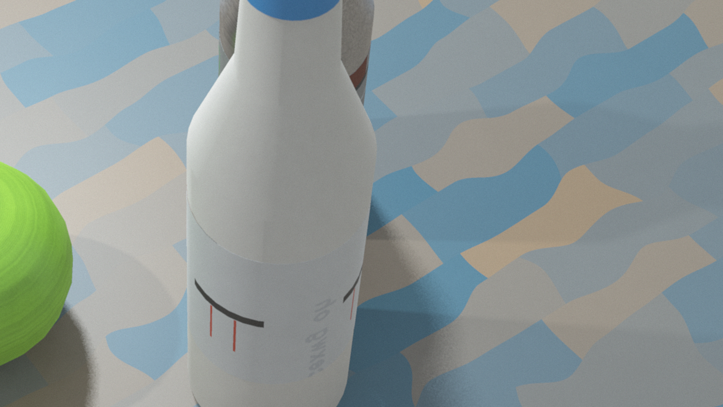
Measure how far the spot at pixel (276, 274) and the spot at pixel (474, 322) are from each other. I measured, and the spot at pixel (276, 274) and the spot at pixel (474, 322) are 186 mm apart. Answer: 186 mm
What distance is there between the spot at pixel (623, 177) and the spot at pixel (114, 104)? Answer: 270 mm
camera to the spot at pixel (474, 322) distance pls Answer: 920 mm
